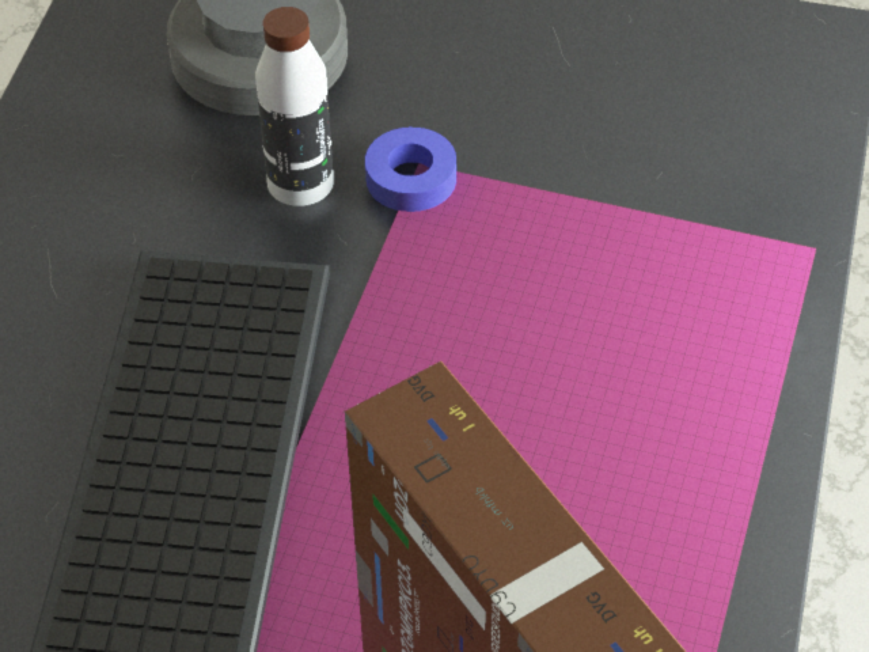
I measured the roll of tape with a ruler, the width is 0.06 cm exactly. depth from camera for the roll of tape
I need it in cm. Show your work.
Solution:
0.06 cm can't be right, so I'll go by the picture.
Real size ≈ 6.3 cm
Opposite edges: (365, 169), (455, 169)
Size in pixels = 455 - 365 = 90 px
Focal length ≈ 1990 px
Distance = focal length · real size / size in pixels = 1990 · 6.3 / 90 = 139.3 cm
